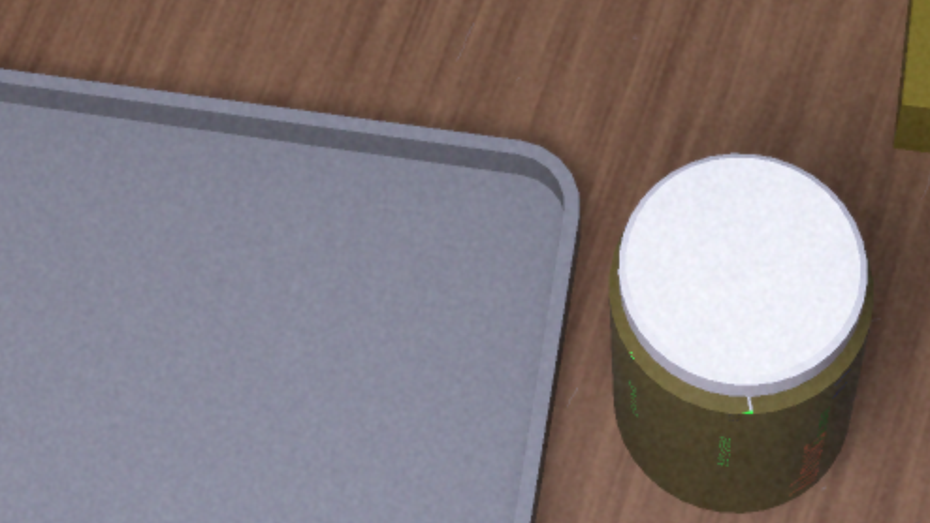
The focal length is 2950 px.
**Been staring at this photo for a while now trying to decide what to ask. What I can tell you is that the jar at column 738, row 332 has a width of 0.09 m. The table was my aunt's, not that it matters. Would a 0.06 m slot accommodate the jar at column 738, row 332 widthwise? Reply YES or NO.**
NO.

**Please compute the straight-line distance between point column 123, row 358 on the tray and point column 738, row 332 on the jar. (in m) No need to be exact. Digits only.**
0.3

